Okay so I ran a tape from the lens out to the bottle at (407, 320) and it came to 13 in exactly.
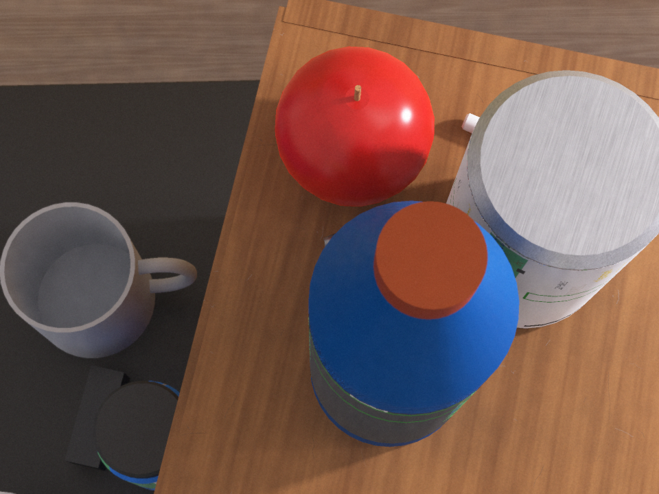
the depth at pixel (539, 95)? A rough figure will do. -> 16 in.
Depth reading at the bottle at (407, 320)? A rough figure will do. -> That's 13 in.
